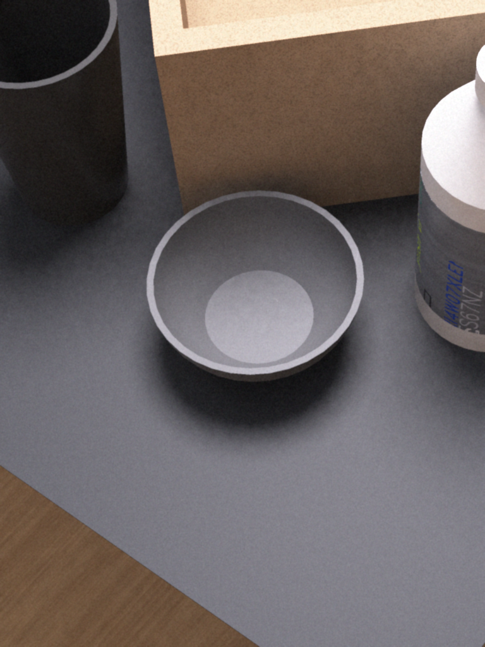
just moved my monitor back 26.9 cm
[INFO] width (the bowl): 9.4 cm
